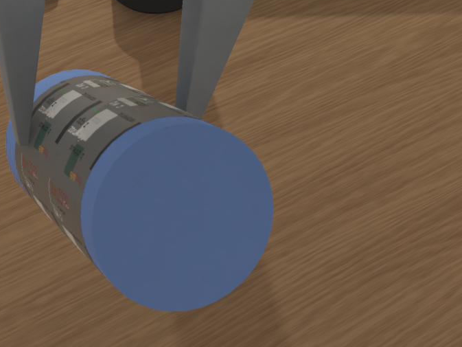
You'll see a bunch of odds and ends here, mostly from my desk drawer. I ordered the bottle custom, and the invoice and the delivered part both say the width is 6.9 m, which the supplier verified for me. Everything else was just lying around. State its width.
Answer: It looks closer to 6.9 centimeters, so I'd double-check that 6.9 m.
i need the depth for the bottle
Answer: about 39.2 centimeters
